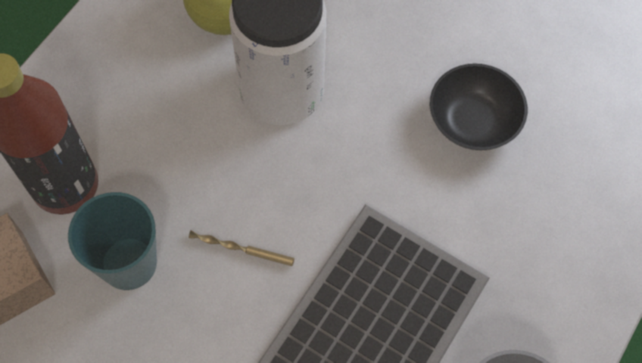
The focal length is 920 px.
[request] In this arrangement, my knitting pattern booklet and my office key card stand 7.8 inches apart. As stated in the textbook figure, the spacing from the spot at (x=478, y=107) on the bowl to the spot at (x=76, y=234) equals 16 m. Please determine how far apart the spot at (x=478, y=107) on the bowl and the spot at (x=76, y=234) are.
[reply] That 16 m doesn't fit this picture. I'd estimate 15.6 inches.
